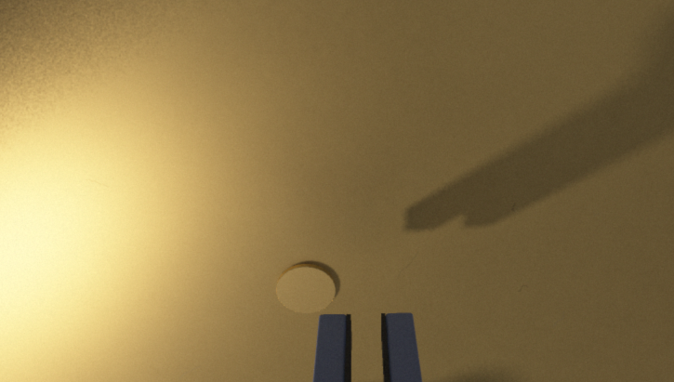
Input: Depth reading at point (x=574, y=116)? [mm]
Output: 150 mm
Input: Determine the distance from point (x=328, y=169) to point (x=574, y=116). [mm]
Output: 80 mm
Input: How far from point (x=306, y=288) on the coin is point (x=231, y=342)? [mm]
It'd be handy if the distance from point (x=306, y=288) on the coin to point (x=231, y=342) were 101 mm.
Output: 42 mm
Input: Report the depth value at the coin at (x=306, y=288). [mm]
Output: 177 mm
